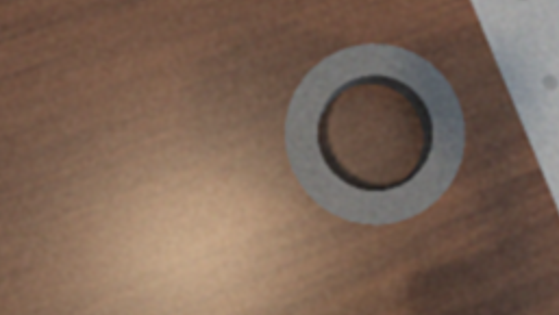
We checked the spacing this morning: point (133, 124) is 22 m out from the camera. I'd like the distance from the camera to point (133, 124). Roughly 22 cm. The 22 m figure must have the wrong number or unit.
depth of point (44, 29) Roughly 22 cm
